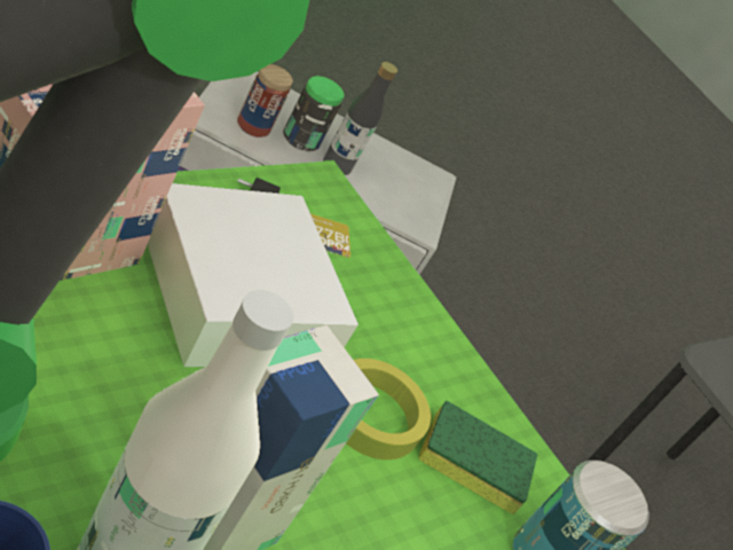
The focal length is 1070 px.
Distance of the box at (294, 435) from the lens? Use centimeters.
70.1cm
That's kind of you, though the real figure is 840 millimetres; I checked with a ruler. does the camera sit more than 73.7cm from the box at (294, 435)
yes
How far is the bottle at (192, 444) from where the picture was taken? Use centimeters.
74.5cm
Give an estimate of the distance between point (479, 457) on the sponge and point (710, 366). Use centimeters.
148.3cm
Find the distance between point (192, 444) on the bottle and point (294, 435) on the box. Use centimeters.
11.5cm
